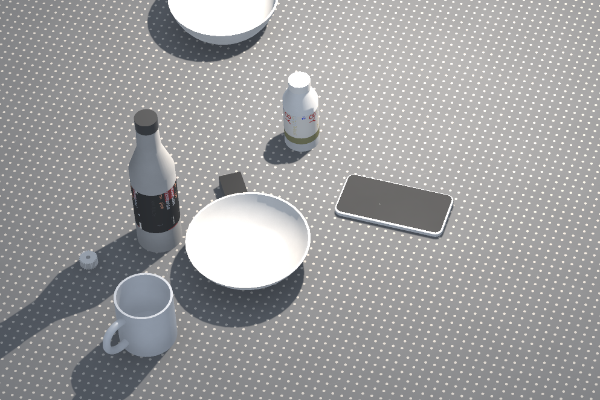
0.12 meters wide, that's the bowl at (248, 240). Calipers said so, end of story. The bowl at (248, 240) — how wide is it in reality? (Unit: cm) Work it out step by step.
Physical size = 12.0 cm (given)
Answer: 12.0 cm
